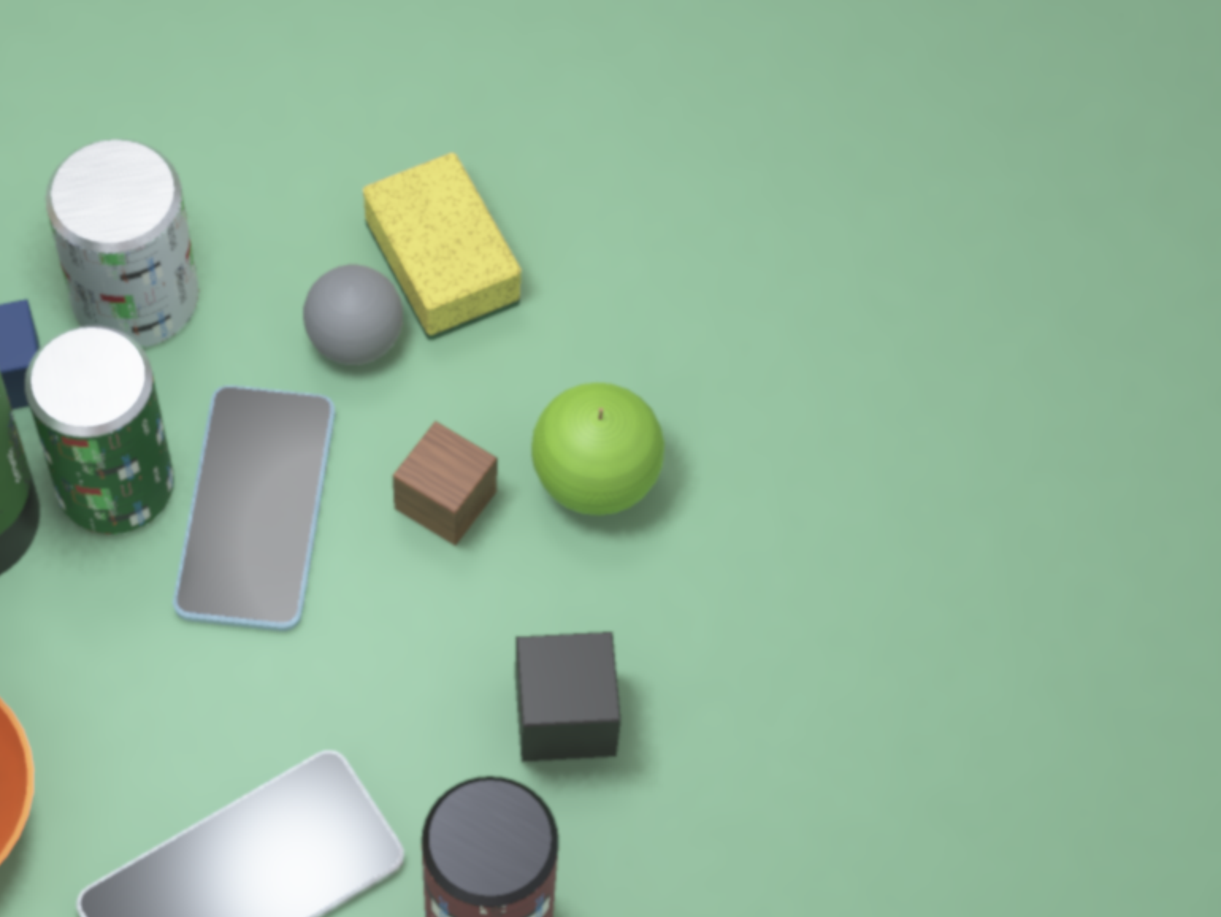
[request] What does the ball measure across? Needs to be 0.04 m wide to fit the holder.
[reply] 0.05 m.
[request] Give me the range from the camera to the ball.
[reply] 1.5 m.
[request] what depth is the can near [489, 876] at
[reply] 1.28 m.
